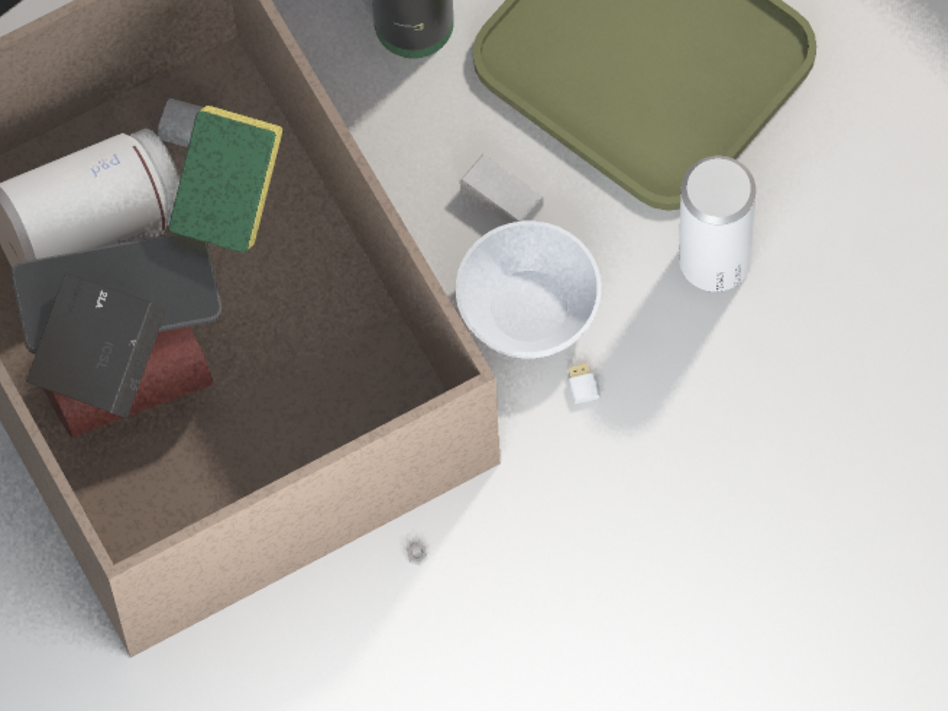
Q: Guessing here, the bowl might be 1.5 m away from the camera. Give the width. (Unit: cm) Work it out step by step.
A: Distance ~ 370.6 cm
Edges: (456, 289), (599, 289)
Span in the image = 599 - 456 = 143 px
Focal length ~ 5110 px
Physical span = distance * span in the image / focal length = 370.6 * 143 / 5110 = 10.4 cm
